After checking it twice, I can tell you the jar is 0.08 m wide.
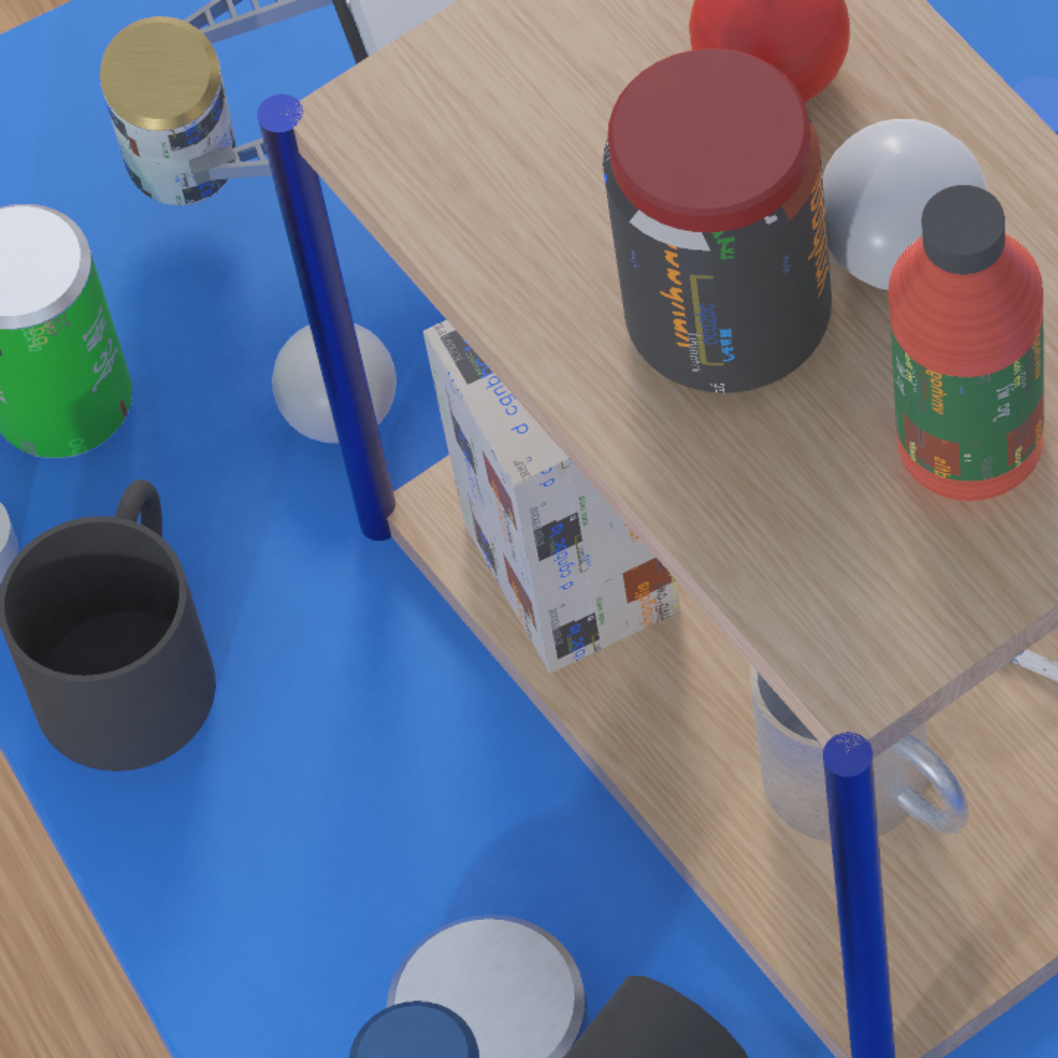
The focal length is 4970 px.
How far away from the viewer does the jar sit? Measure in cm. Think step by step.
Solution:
True size ≈ 8.0 cm, as given
Edge pixels: (614, 235), (823, 205)
Size in the image = √((823 − 614)² + (235 − 205)²) = 211 px
Distance = focal length × true size / size in the image = 4970 × 8.0 / 211 = 188.4 cm
